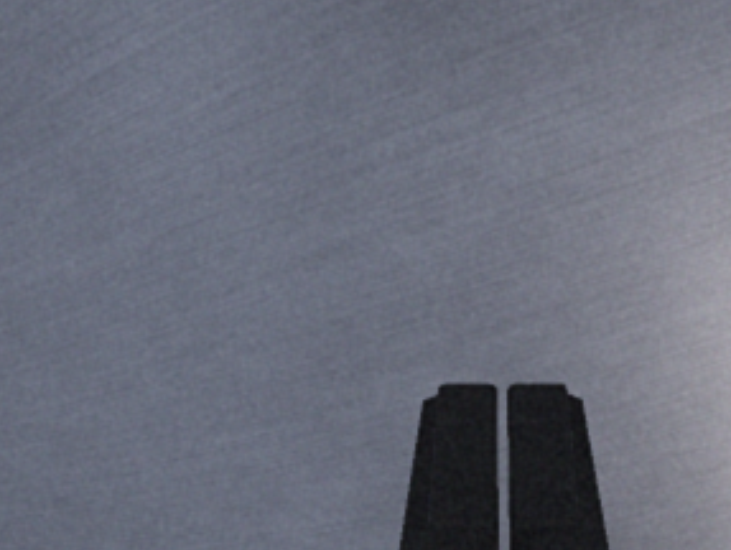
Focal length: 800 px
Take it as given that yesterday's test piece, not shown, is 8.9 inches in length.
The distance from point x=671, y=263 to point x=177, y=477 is 6.8 inches.
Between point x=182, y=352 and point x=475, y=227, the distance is 3.6 inches.
